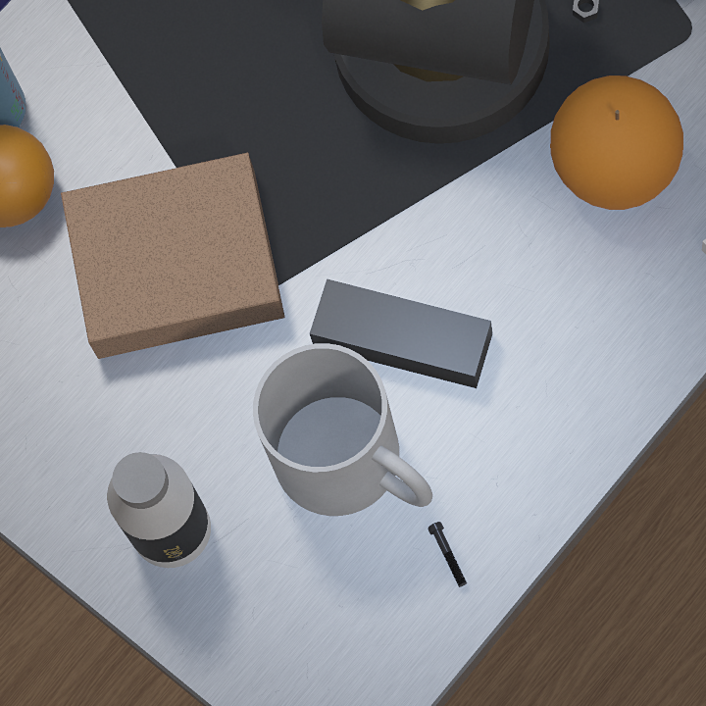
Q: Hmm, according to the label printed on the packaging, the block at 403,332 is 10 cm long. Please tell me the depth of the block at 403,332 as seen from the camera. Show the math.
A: Physical size = 10.0 cm (as stated)
Endpoints: (317, 311), (486, 355)
Apparent size = √((486 - 317)² + (355 - 311)²) = 175 px
Focal length ≈ 2610 px
Distance from the camera = focal length × physical size / apparent size = 2610 × 10.0 / 175 = 149.1 cm
